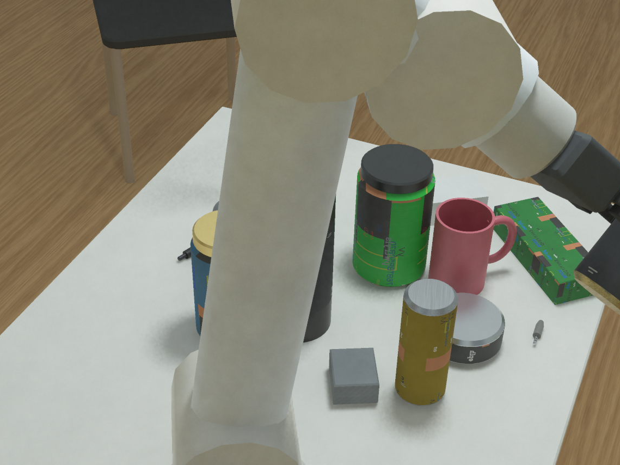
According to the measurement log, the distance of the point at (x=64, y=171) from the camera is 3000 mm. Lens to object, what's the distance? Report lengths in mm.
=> 3000
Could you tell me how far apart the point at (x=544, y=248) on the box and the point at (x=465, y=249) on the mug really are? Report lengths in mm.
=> 124
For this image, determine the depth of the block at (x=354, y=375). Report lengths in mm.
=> 1049
